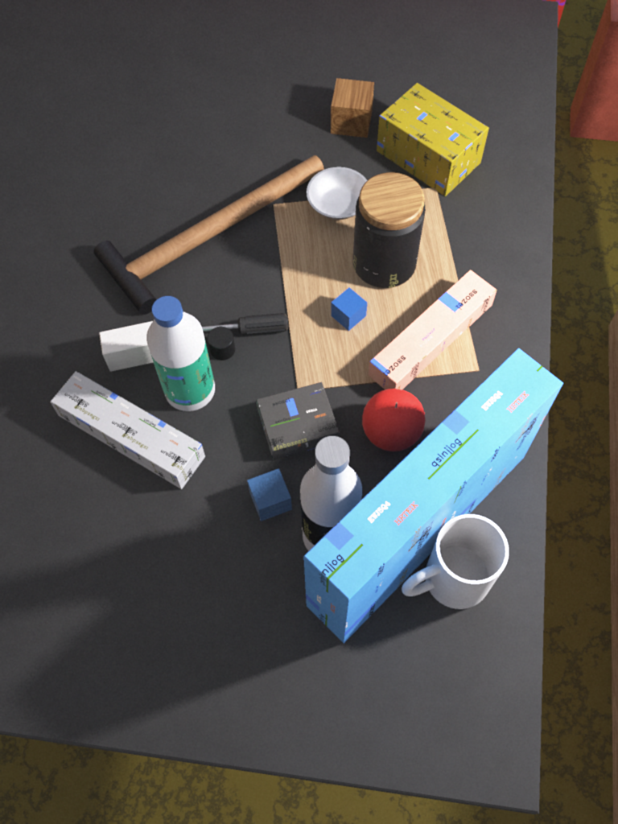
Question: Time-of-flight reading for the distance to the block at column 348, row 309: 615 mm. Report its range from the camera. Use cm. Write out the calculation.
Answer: Distance from the camera = 61.5 cm, as given
Answer: 61.5 cm
